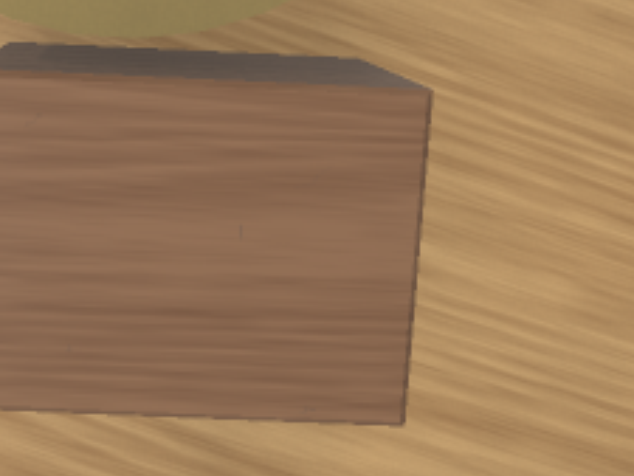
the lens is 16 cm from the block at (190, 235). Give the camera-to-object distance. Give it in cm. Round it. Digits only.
16

